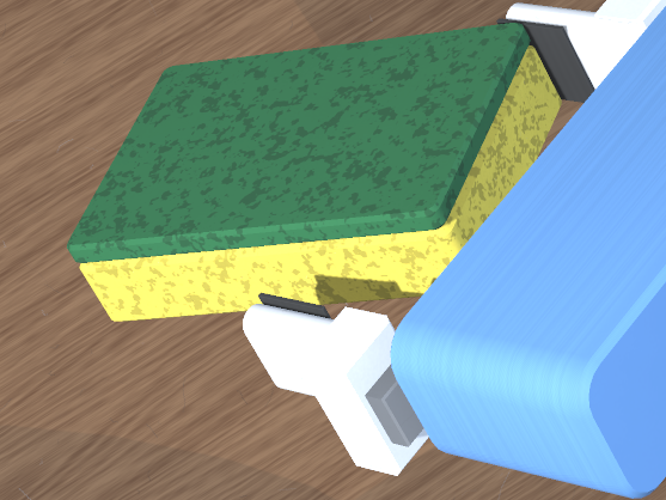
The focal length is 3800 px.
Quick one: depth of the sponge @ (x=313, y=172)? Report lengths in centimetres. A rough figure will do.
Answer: approximately 89 cm
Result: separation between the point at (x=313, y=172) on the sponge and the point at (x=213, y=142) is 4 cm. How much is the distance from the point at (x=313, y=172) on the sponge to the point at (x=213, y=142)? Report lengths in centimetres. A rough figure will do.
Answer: 4 cm
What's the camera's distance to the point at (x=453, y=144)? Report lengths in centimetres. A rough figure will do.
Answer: approximately 91 cm
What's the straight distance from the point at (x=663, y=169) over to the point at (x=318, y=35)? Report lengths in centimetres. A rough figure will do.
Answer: approximately 135 cm
